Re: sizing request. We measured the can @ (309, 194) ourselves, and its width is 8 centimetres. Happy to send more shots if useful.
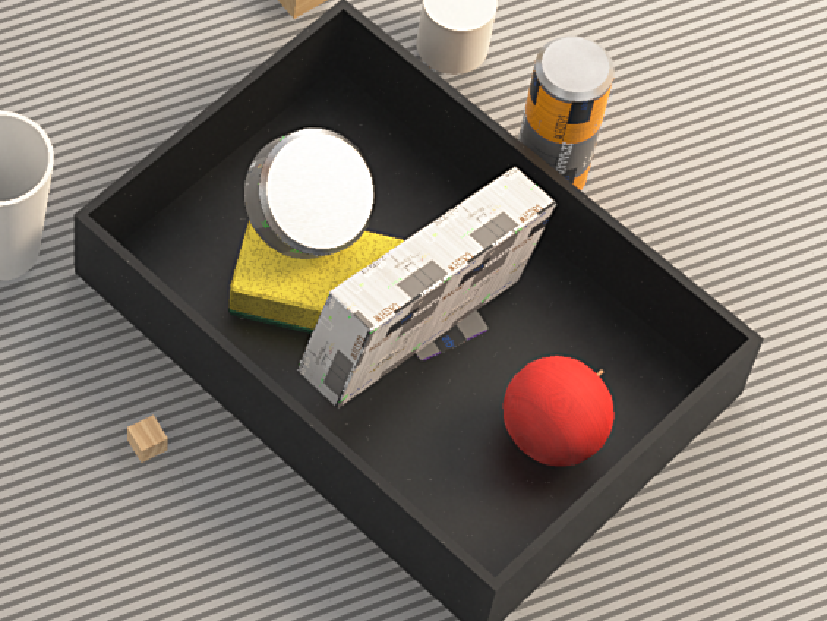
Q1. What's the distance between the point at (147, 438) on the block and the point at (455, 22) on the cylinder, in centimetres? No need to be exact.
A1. 35 centimetres

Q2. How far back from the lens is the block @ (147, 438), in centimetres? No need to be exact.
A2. 171 centimetres

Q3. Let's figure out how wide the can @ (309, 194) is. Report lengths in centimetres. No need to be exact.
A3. 8 centimetres

